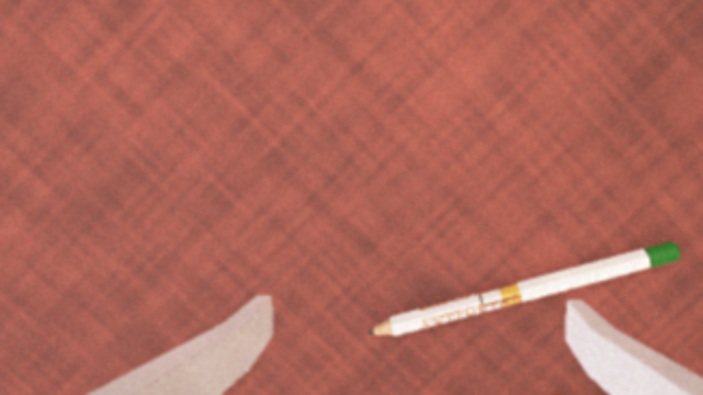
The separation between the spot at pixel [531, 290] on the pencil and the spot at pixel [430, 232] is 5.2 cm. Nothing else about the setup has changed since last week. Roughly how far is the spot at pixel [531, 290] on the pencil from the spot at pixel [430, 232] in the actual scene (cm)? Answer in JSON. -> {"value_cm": 5.2}
